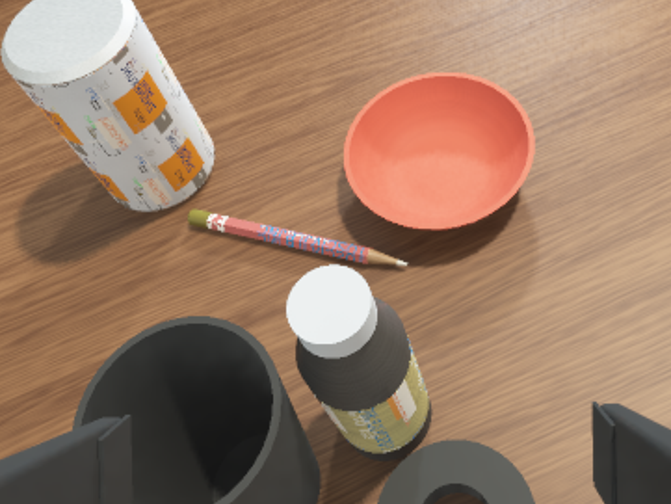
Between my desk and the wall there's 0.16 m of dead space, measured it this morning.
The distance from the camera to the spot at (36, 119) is 0.54 m.
